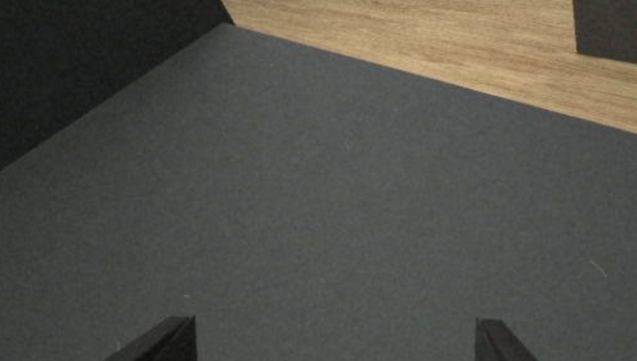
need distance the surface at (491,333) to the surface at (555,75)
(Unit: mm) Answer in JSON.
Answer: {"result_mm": 1432}
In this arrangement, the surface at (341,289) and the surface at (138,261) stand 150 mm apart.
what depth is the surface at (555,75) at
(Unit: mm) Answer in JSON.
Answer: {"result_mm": 1327}
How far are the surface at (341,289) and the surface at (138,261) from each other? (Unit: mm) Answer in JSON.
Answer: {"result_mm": 150}
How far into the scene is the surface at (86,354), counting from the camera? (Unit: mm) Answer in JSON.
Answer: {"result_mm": 280}
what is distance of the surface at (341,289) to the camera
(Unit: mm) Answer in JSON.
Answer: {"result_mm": 234}
